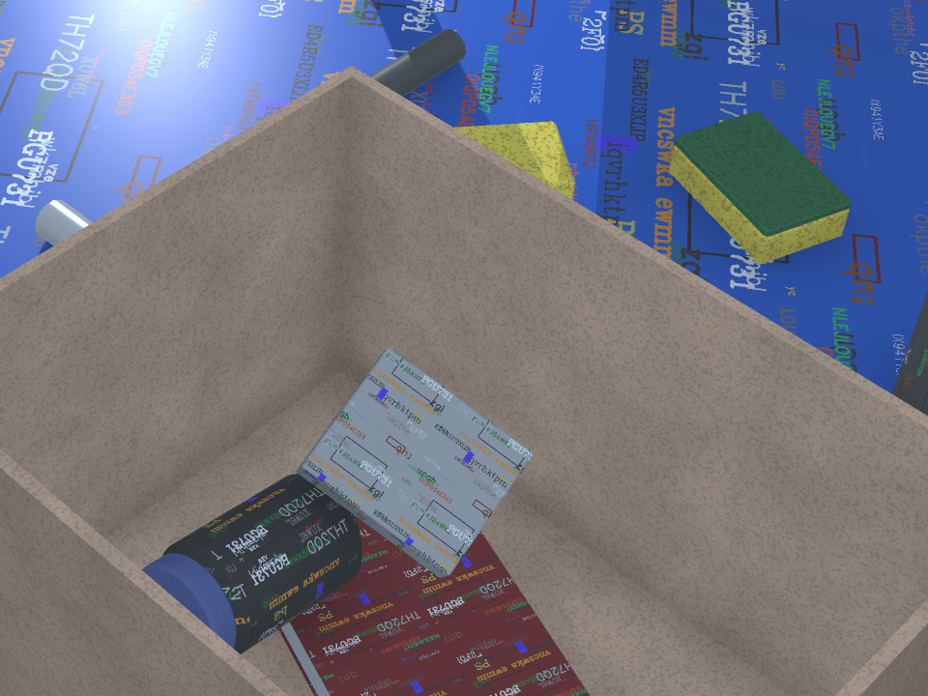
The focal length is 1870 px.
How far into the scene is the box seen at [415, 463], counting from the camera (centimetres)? 91.2 cm
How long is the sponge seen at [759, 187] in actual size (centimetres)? 10.8 cm
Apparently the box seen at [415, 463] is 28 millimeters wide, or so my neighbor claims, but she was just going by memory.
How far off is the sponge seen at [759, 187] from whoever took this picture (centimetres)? 119.2 cm
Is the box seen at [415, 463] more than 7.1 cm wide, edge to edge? yes
